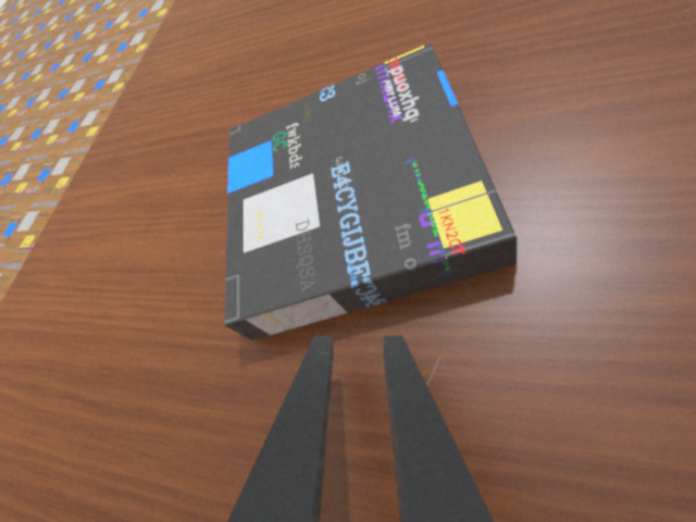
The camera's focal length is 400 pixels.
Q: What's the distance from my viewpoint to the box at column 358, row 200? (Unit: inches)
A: Looks like 7.1 inches.
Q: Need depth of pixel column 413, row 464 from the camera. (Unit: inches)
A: I'd estimate 3.7 inches.
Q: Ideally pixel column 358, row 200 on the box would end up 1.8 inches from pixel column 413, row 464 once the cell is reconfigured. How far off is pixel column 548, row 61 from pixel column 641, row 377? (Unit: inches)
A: Close to 6.4 inches.
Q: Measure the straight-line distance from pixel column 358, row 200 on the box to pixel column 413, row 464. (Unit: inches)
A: Roughly 4.5 inches.
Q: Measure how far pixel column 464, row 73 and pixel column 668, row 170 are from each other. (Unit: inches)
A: About 4.5 inches.
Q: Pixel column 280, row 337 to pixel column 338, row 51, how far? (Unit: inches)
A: The distance is about 8.1 inches.
